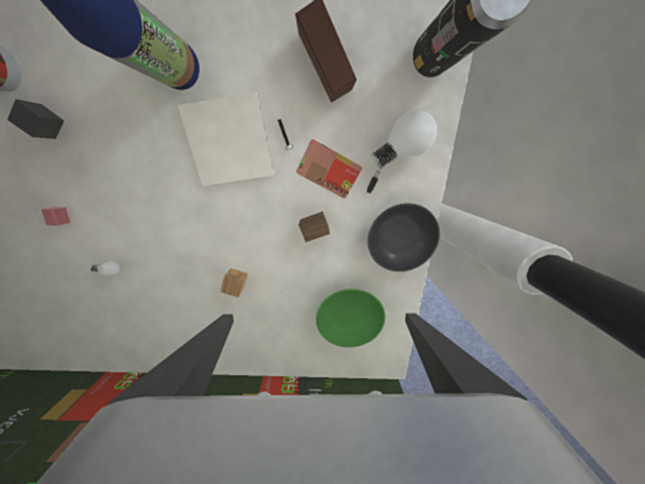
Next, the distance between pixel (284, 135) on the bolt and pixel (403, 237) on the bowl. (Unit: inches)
9 in.
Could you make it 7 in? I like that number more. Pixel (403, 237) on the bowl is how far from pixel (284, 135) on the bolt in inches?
9 in.
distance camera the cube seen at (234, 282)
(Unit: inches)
15 in.
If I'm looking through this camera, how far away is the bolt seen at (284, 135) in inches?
13 in.
